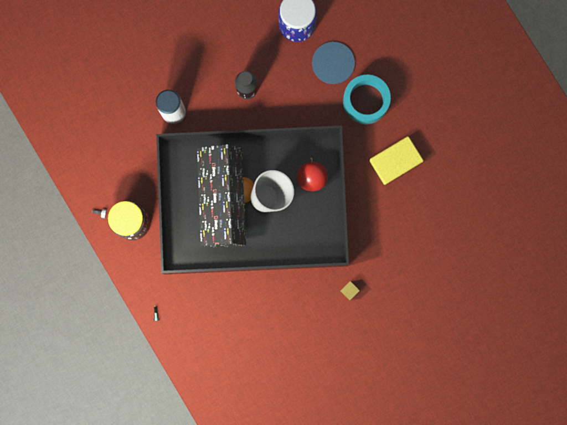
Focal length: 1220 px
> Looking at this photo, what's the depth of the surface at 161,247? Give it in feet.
Roughly 8.5 ft
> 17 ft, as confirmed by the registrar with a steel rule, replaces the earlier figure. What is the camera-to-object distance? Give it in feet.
17 ft
